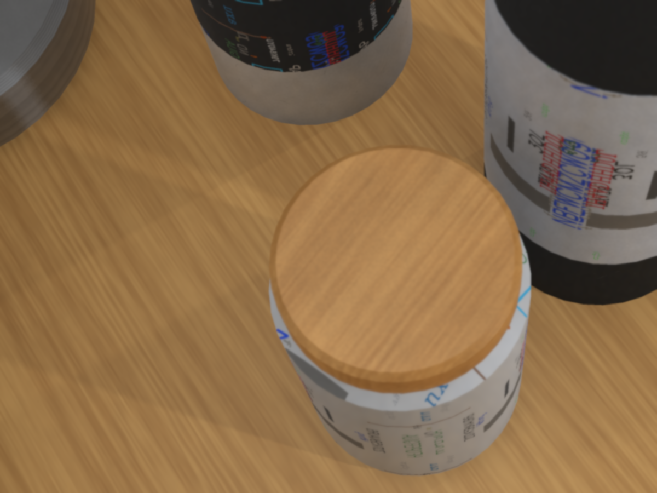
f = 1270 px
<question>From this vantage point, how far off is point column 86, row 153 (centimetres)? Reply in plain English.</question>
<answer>Maybe 47.2 cm.</answer>
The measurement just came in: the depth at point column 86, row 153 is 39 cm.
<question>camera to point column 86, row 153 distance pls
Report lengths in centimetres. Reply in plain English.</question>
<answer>It's 39 cm away.</answer>
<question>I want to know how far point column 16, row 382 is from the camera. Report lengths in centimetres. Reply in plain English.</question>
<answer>36.6 cm.</answer>
